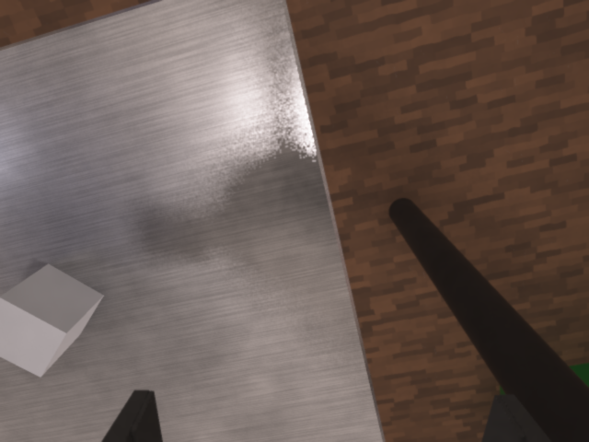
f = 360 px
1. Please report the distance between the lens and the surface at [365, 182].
45.8 inches
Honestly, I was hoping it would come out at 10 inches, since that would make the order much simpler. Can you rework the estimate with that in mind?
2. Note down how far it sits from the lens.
45.8 inches
